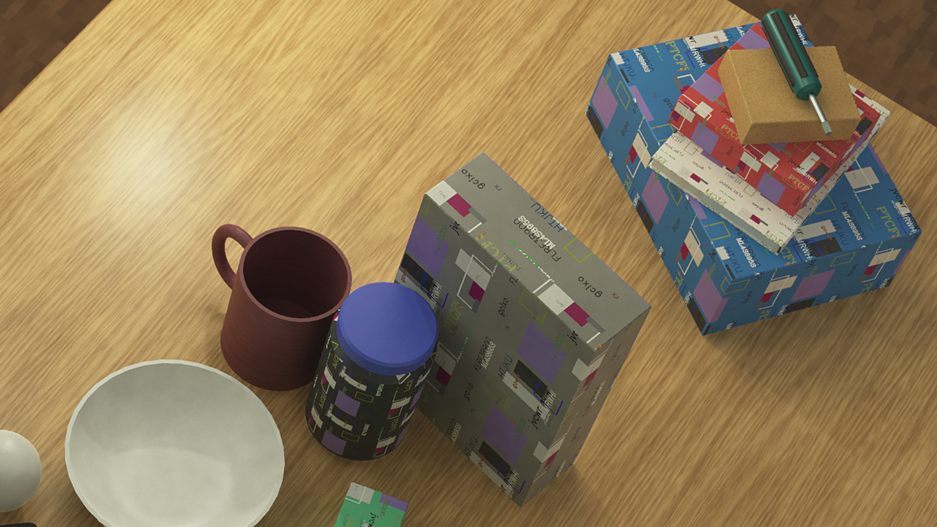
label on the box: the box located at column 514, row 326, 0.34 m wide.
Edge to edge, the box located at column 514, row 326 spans 0.34 m.
